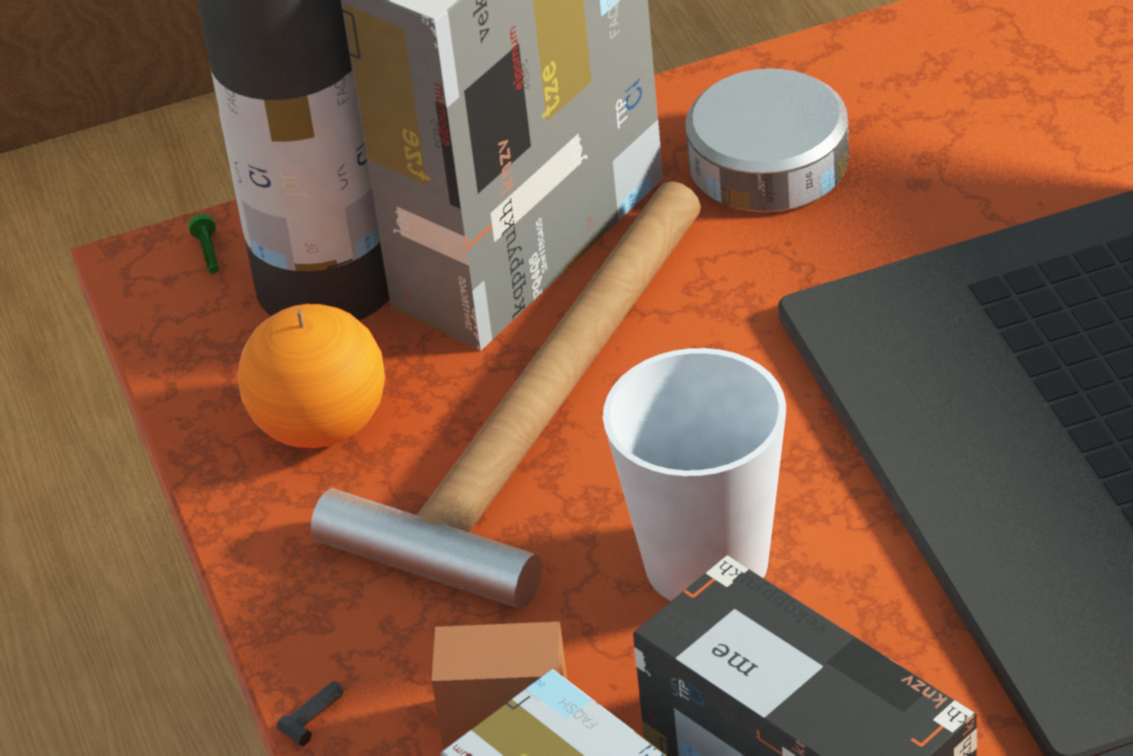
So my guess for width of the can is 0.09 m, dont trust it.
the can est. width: 0.08 m
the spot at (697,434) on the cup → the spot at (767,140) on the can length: 0.24 m
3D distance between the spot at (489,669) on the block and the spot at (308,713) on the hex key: 0.1 m
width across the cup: 0.07 m
